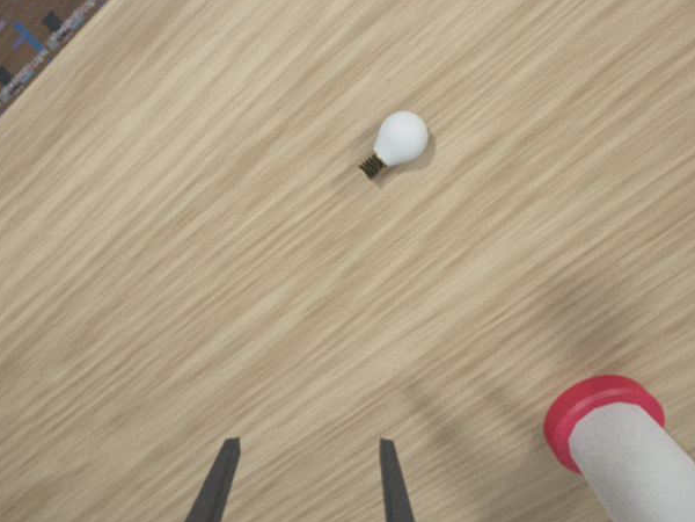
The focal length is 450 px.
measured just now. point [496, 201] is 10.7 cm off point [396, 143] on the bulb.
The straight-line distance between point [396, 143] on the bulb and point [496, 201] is 10.7 cm.
